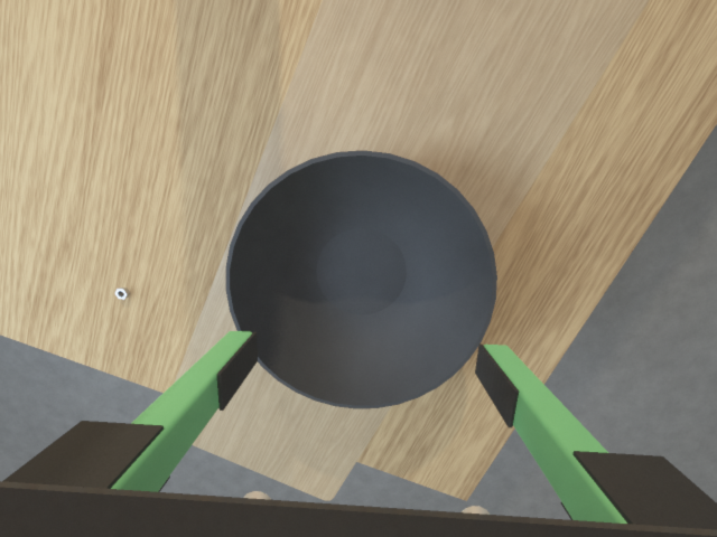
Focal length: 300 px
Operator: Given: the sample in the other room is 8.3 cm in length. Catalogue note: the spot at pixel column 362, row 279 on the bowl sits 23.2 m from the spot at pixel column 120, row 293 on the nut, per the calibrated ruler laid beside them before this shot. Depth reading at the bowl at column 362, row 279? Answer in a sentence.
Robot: I'd say 26.8 cm.
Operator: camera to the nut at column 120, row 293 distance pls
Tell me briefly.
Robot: Somewhere near 28.3 cm.
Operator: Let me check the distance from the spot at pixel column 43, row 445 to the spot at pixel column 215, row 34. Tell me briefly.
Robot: 202.9 cm
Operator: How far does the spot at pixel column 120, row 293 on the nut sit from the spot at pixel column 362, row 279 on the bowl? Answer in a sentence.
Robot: That 23.2 m doesn't fit this picture. I'd estimate 23.2 cm.
